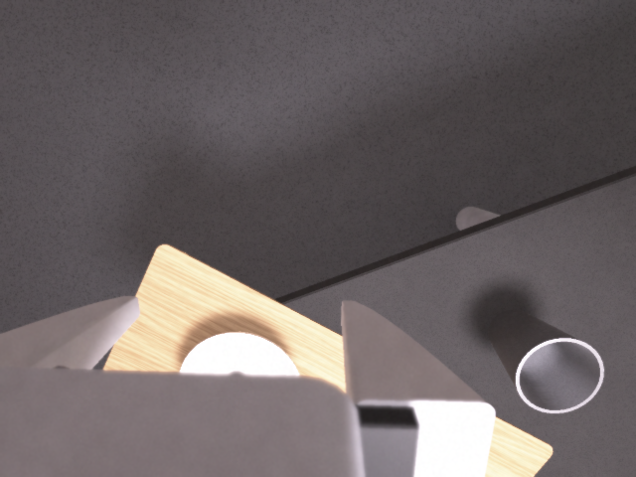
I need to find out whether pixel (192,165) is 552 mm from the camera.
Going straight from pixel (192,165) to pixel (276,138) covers 298 mm.
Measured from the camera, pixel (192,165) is 1146 mm away.
